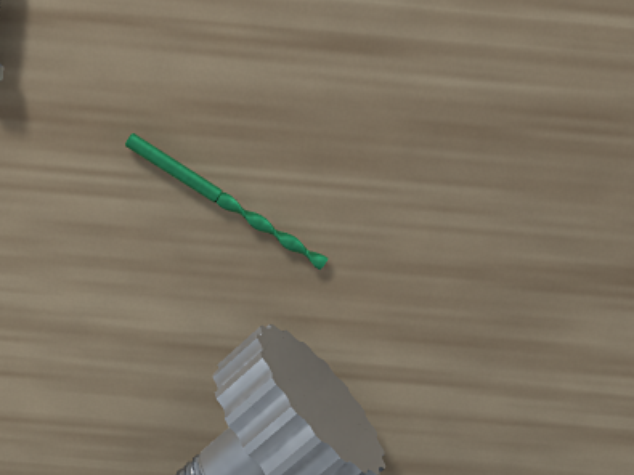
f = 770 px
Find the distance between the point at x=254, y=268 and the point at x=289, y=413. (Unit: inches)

2 inches

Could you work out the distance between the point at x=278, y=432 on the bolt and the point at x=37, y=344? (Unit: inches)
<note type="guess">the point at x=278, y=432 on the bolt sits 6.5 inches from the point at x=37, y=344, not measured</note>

3.2 inches

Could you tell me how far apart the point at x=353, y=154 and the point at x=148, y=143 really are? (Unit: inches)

2.1 inches

